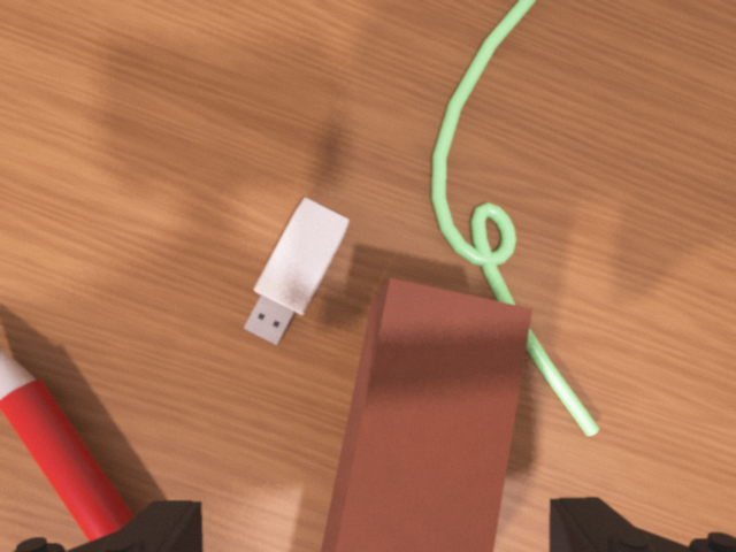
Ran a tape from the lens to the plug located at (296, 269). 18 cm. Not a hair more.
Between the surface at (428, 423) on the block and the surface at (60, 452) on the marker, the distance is 11 cm.
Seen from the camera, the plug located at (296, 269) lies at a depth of 18 cm.
